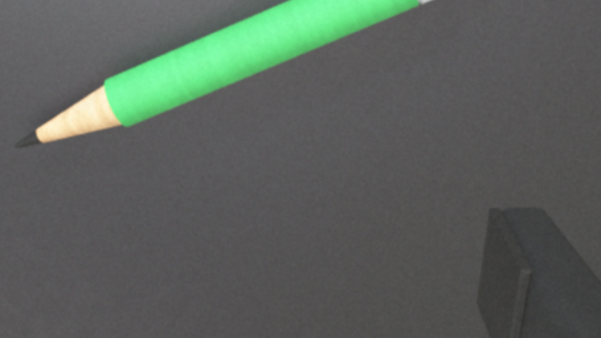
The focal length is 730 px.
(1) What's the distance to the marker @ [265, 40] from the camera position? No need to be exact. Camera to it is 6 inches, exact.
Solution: 6 inches
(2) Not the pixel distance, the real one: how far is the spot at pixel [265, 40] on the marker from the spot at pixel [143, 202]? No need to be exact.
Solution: 2 inches
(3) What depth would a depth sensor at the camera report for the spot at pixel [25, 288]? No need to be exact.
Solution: 8 inches
